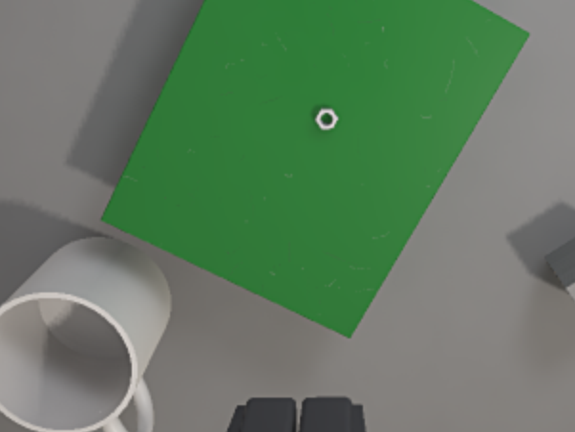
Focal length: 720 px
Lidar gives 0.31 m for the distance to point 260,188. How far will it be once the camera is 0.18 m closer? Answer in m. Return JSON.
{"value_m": 0.13}
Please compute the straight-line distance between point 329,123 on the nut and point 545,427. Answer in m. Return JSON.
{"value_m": 0.218}
